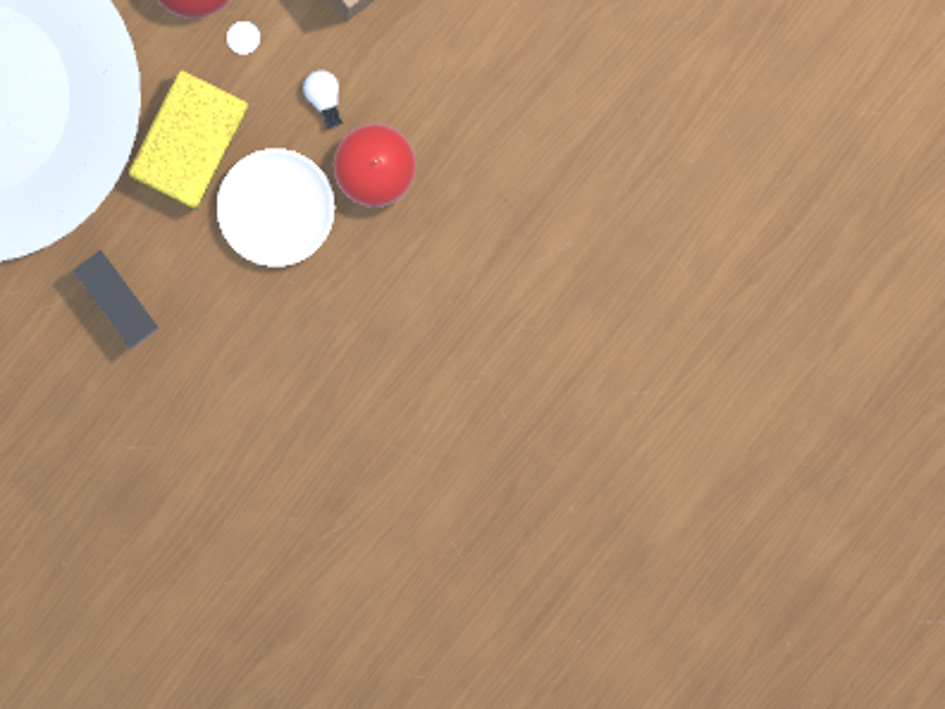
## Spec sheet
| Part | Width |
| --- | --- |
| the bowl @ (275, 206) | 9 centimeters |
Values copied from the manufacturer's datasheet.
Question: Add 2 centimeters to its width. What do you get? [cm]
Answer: 11 centimeters.

